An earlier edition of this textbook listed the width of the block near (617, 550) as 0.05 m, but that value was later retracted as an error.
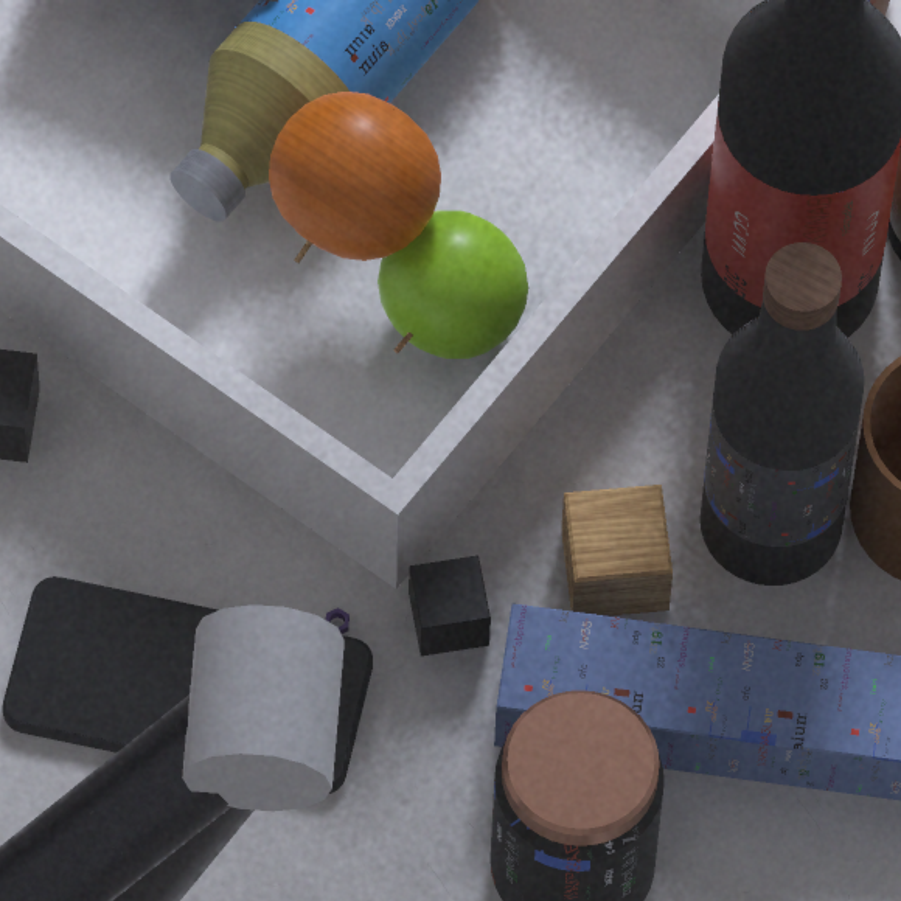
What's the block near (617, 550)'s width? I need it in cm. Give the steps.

Depth ≈ 304.8 cm
Edges: (565, 556), (669, 547)
Apparent size = √((669 − 565)² + (556 − 547)²) = 104 px
Focal length ≈ 7410 px
Physical size = depth × apparent size ÷ focal length = 304.8 × 104 ÷ 7410 = 4.3 cm
